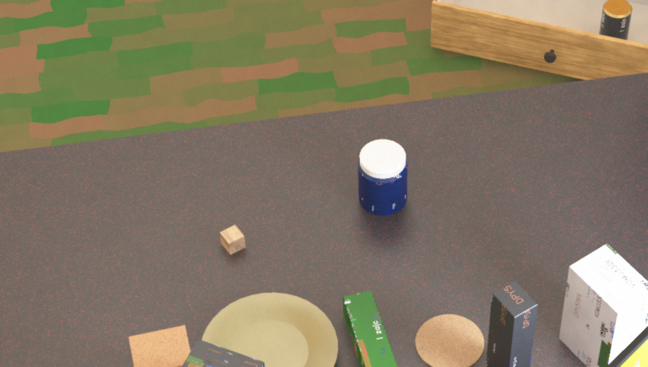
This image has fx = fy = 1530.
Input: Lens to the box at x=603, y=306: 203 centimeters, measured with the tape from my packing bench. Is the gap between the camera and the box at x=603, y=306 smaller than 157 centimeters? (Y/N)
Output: N
